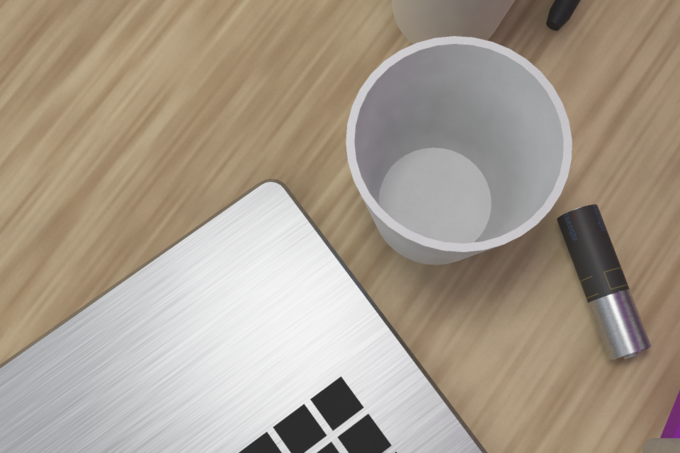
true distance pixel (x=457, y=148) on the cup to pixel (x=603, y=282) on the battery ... 9 centimetres
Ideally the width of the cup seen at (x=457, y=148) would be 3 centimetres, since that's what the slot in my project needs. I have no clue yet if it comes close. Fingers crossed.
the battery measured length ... 7 centimetres
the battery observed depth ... 39 centimetres
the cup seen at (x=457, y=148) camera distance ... 41 centimetres
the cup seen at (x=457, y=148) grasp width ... 8 centimetres
